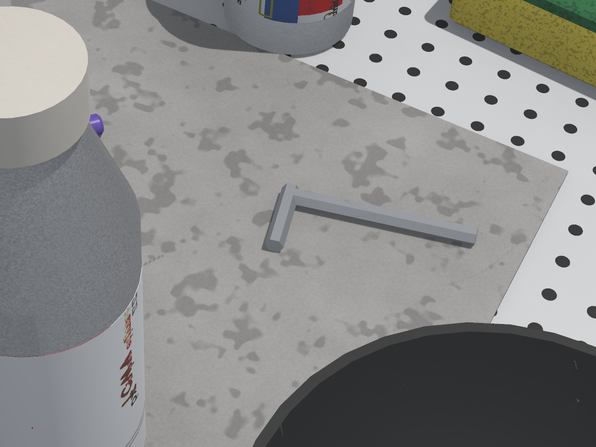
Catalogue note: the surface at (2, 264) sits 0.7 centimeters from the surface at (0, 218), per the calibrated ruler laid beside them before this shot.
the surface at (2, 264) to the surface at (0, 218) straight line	0.7 centimeters
